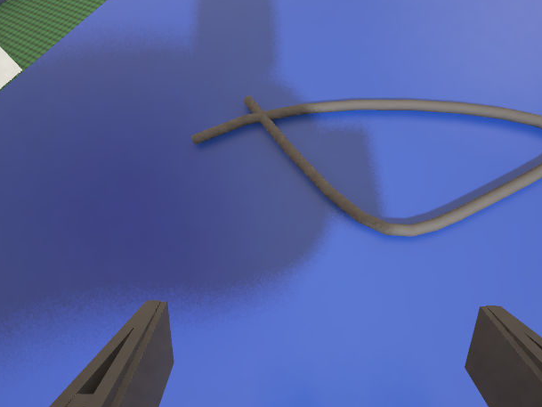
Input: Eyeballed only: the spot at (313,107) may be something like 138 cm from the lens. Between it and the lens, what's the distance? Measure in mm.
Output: 213
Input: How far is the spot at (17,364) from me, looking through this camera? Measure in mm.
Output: 176
